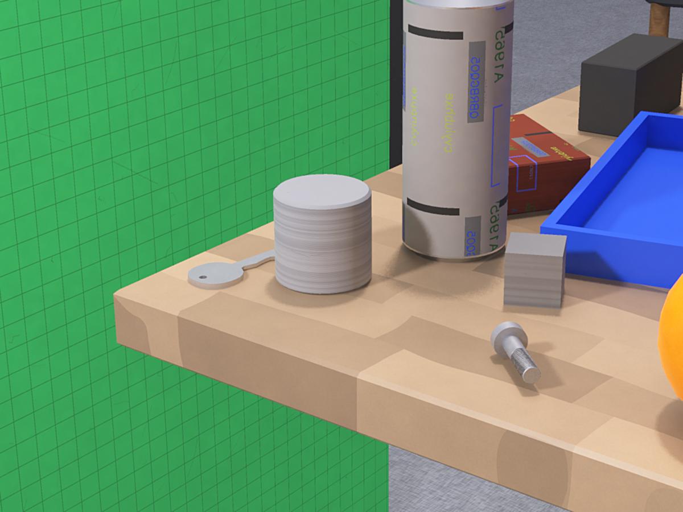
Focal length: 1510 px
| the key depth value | 0.74 metres |
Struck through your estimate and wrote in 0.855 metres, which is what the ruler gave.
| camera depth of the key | 0.855 metres |
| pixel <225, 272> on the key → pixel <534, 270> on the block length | 0.175 metres |
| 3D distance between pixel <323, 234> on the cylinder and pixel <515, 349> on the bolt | 0.136 metres |
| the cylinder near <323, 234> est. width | 0.053 metres |
